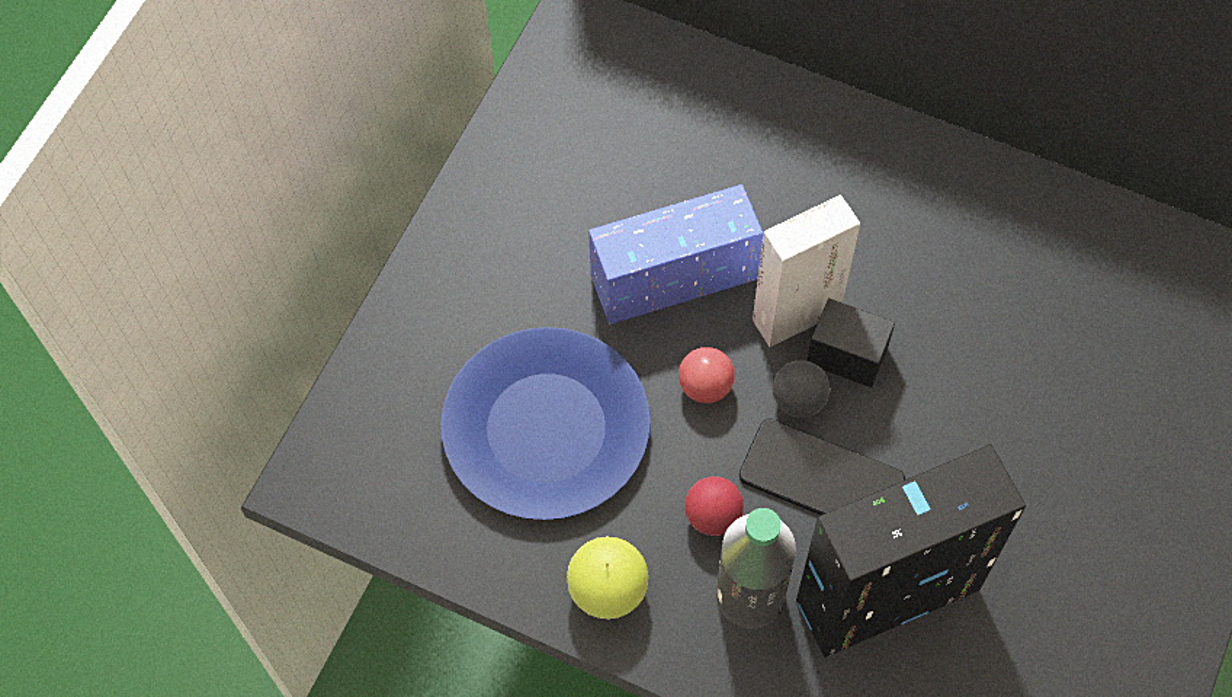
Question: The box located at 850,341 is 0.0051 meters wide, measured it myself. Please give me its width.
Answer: 0.0051 meters can't be right. It looks like about 0.07 meters.

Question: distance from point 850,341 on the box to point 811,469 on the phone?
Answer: Around 0.13 meters.

